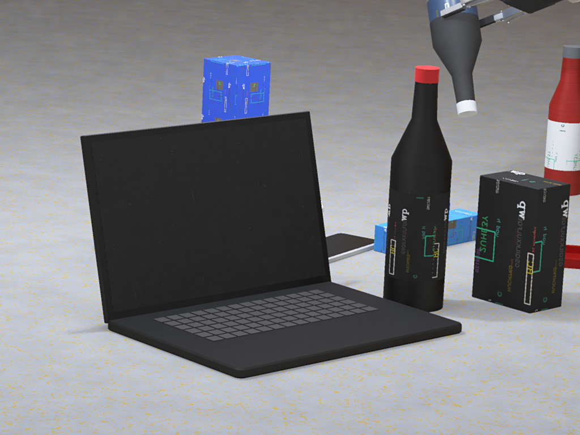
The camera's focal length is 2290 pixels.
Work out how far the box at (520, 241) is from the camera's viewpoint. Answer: approximately 2.86 m
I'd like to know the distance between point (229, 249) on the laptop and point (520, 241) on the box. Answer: approximately 0.36 m
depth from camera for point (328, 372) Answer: approximately 2.56 m
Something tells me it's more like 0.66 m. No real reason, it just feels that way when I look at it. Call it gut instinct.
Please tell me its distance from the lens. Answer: approximately 2.56 m
